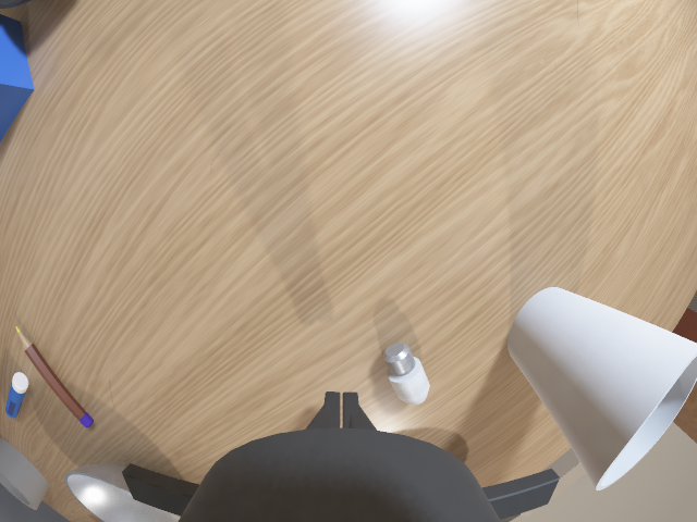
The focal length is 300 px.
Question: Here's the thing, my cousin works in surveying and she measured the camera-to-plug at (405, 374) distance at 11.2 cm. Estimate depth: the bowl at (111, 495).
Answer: The depth is 13.2 cm.

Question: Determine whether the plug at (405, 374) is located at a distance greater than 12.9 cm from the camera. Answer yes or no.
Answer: No.

